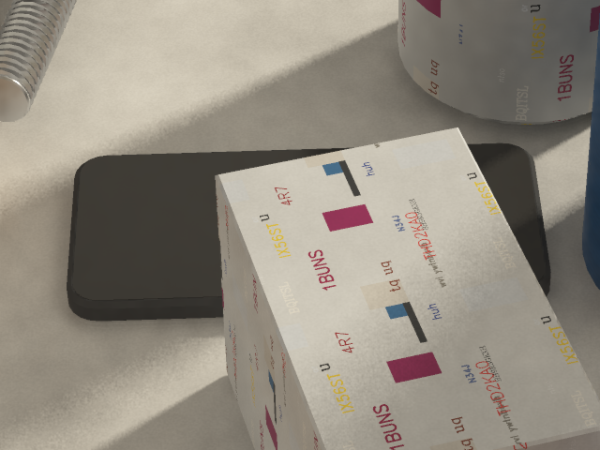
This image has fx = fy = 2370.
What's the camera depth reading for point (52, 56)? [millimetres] 785 millimetres
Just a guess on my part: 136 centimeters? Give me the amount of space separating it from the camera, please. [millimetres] 785 millimetres
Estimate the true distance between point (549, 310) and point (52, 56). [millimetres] 250 millimetres
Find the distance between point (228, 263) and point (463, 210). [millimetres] 68 millimetres
